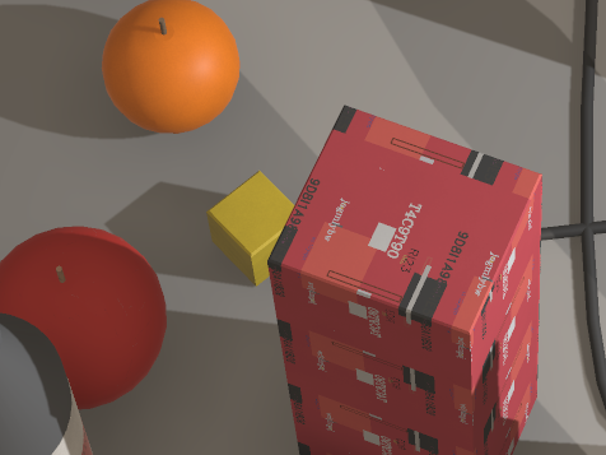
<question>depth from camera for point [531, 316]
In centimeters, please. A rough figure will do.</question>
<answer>107 centimetres.</answer>
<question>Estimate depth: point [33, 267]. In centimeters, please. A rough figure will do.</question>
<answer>113 centimetres.</answer>
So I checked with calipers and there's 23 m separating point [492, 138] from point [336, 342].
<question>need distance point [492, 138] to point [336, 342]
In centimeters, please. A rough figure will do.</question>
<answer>23 m can't be right. It looks like about 23 centimetres.</answer>
